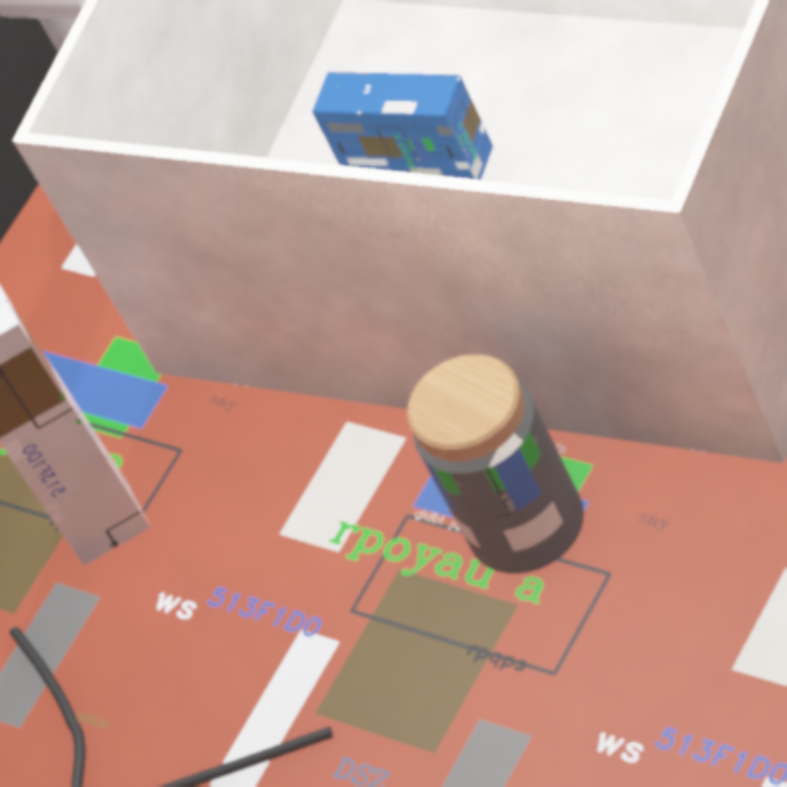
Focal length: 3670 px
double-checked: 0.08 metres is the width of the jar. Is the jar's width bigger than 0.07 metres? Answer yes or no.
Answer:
Yes.
